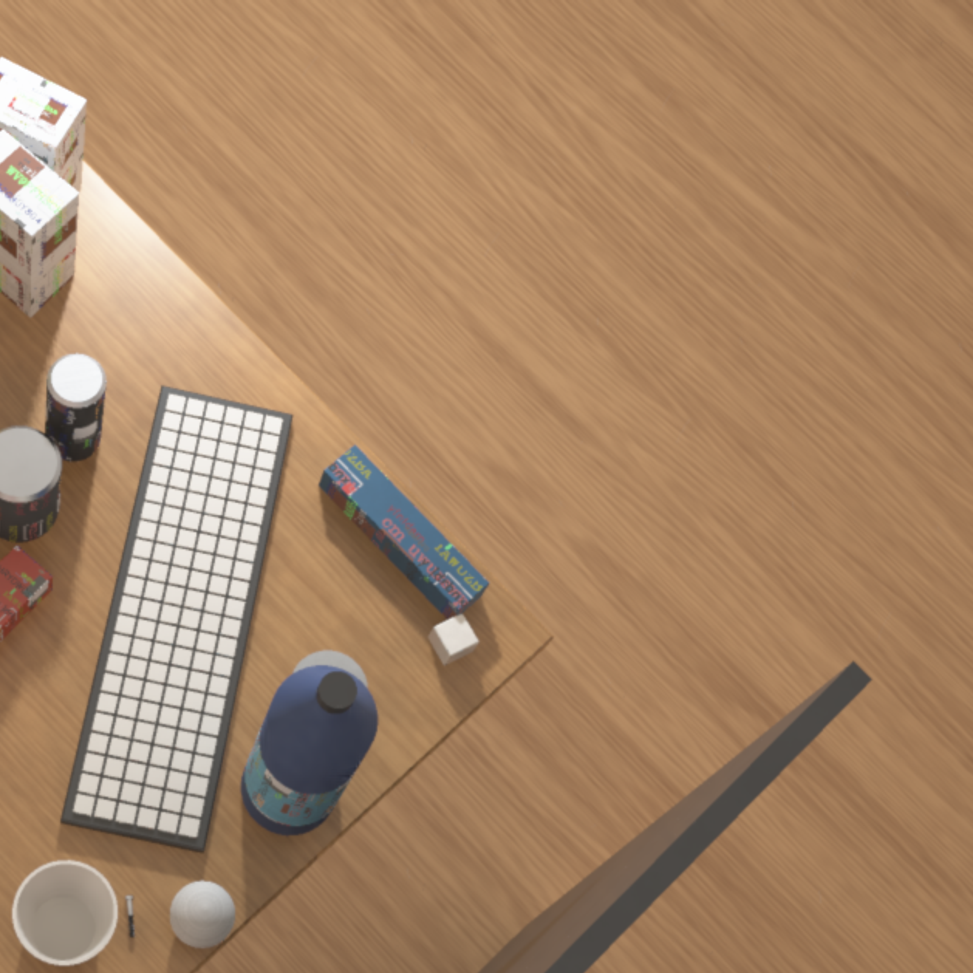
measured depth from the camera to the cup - 1.83 m.
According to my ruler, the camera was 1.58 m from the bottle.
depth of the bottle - 1.58 m.
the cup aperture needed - 0.08 m.
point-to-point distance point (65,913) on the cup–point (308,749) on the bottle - 0.3 m.
